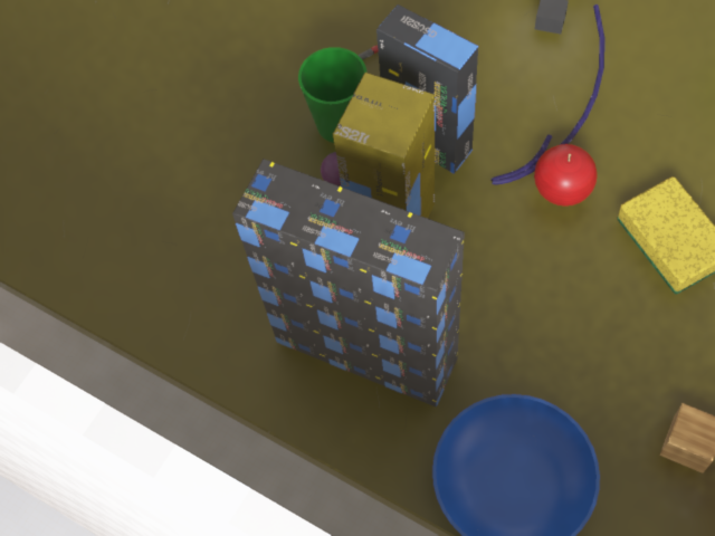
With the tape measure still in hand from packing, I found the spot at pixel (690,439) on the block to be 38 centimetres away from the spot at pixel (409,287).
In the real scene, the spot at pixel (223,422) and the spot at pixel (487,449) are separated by 96 centimetres, point to point.
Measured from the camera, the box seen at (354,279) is 98 centimetres away.
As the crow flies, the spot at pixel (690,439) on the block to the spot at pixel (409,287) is 38 centimetres.
